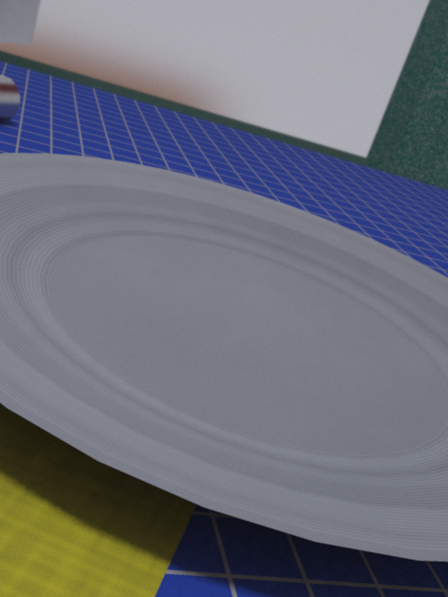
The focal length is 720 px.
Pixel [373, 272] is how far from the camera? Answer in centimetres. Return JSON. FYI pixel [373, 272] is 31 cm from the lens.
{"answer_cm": 31}
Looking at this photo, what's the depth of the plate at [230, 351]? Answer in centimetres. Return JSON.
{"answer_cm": 21.4}
